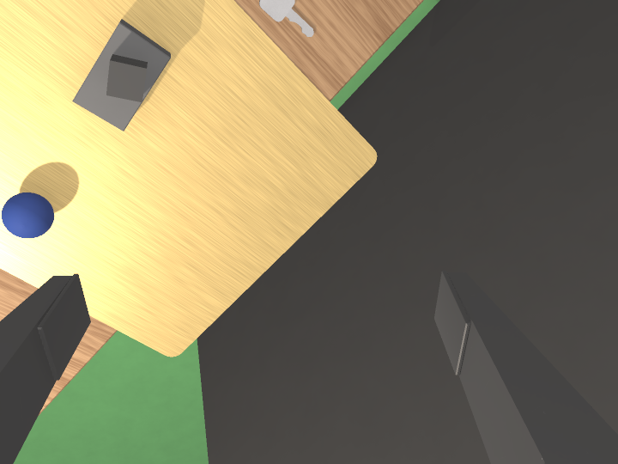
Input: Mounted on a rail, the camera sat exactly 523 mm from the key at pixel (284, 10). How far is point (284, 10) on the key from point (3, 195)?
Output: Measured in 3D, the distance from point (284, 10) on the key to point (3, 195) is 360 mm.
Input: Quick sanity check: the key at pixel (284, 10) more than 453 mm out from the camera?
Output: yep
